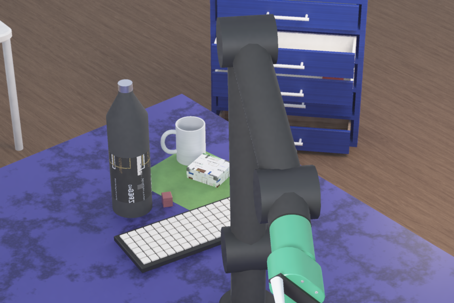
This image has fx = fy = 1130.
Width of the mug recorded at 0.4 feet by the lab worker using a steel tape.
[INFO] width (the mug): 0.4 feet
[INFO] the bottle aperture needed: 0.3 feet
